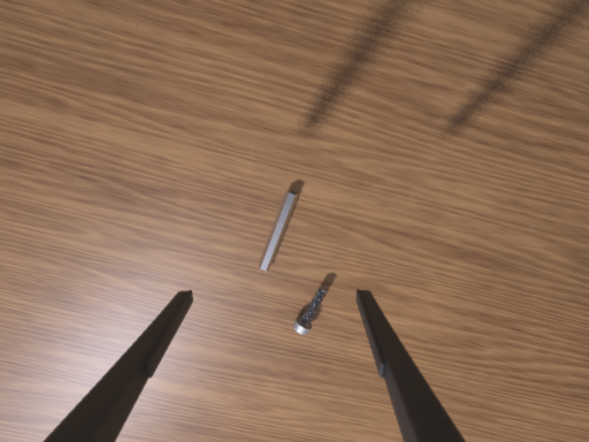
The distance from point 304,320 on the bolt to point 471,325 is 4.3 inches.
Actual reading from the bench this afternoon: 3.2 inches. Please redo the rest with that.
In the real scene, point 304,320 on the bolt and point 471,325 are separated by 3.2 inches, point to point.
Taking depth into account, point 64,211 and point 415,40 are 6.3 inches apart.
